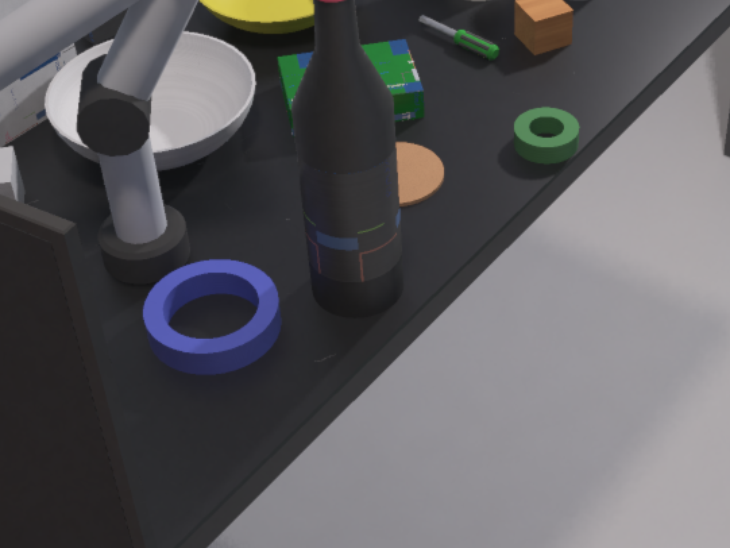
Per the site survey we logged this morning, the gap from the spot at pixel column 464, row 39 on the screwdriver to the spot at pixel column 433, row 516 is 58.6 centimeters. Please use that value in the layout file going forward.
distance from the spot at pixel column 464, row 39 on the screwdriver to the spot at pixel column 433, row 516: 58.6 centimeters.
